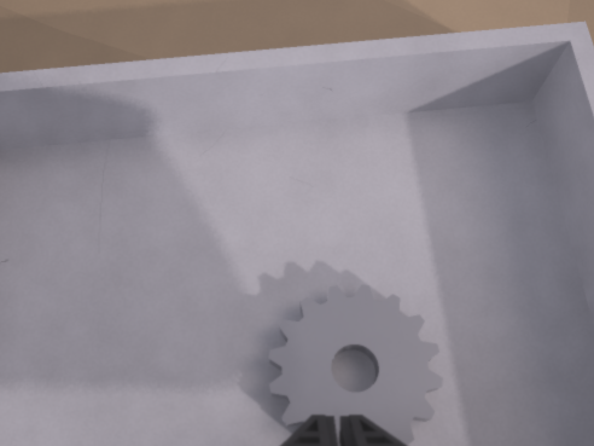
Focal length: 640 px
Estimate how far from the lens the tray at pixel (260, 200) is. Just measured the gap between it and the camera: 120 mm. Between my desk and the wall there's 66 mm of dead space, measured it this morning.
120 mm
